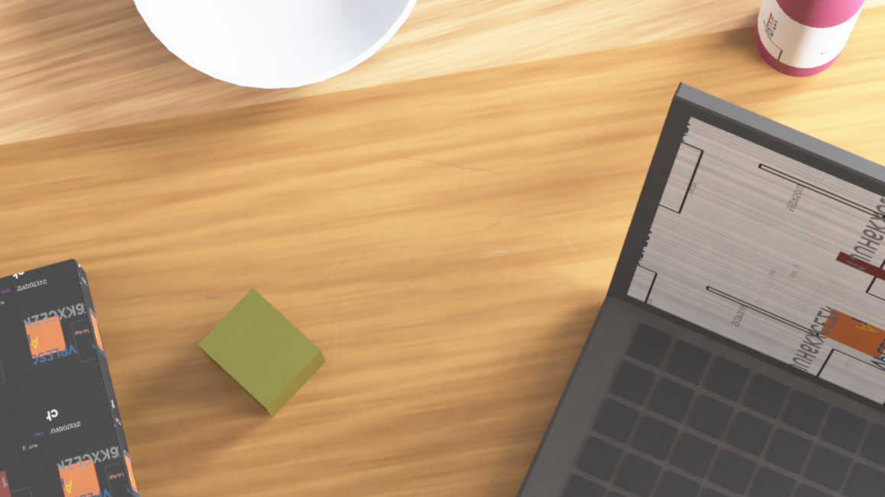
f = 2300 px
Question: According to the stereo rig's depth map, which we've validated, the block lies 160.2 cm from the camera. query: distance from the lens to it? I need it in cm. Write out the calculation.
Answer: Depth = 160.2 cm (given)
No estimate is needed, so the answer is 160.2 cm.
